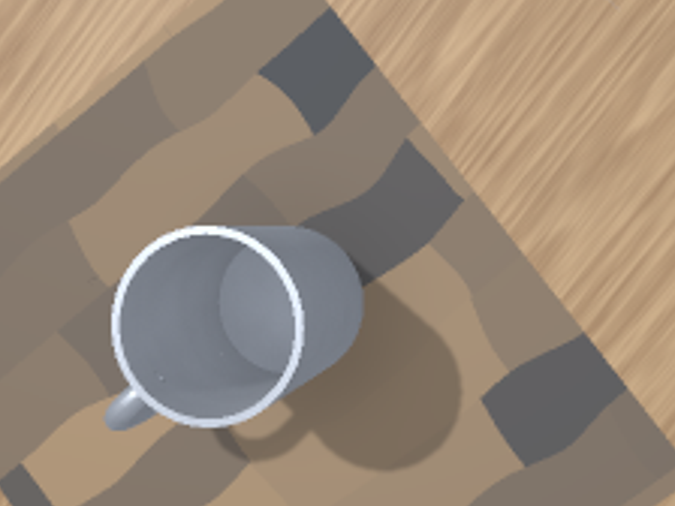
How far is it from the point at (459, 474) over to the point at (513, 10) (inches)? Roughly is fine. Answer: About 8 inches.
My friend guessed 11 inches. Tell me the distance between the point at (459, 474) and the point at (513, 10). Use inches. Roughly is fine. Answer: About 8 inches.
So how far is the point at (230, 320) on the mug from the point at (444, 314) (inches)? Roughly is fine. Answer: About 4 inches.
